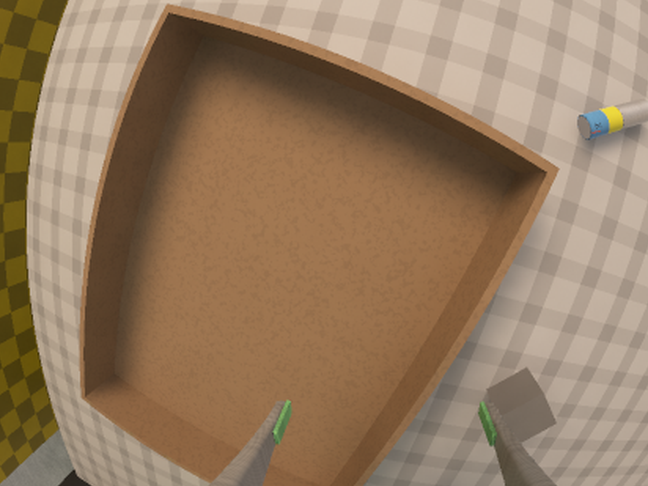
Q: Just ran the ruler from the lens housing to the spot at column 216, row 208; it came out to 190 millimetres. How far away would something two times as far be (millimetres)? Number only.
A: 380
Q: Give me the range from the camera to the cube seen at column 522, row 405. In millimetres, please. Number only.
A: 152
